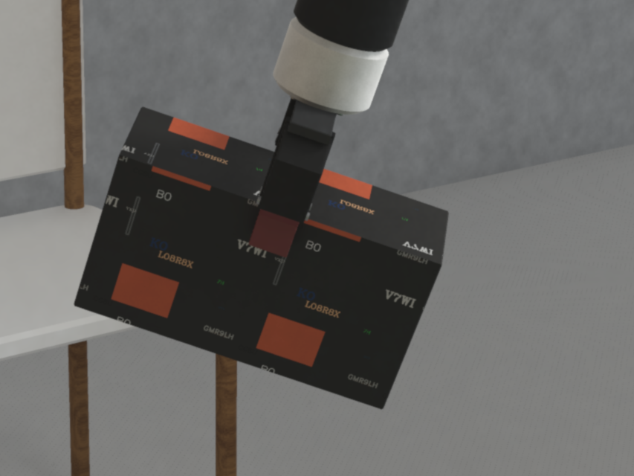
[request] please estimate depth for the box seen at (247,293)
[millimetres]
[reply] 1132 millimetres.
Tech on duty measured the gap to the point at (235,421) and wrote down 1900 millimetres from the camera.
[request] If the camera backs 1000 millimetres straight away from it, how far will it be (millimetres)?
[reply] 2900 millimetres.
